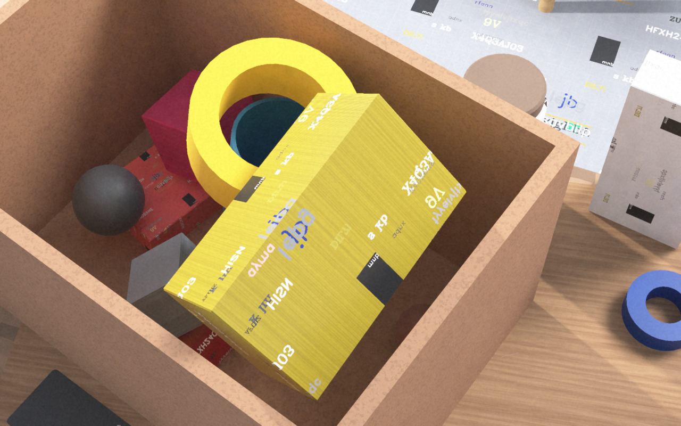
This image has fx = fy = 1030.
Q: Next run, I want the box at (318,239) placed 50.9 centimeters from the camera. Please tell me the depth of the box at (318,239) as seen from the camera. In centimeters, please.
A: approx. 58.3cm
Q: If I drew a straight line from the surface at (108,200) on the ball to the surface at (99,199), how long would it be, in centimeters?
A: approx. 0.7cm
